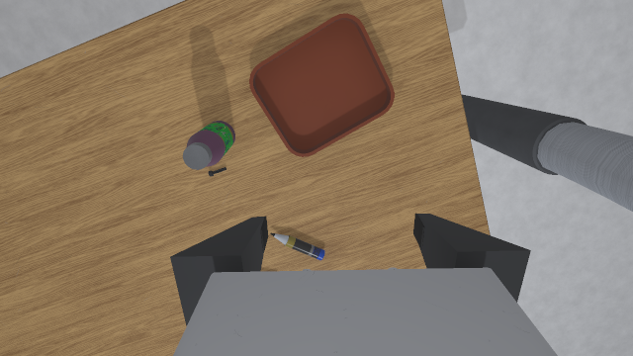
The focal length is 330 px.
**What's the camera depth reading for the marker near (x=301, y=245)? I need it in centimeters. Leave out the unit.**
54

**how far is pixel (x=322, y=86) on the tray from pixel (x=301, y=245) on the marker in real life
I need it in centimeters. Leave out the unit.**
25.5

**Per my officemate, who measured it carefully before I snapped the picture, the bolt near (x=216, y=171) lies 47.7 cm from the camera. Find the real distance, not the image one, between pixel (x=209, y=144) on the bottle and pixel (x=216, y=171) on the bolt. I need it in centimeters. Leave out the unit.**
11.1

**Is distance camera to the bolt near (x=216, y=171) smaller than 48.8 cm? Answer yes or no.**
Yes.

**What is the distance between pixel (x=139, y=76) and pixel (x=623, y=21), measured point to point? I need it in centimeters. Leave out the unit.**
154.2

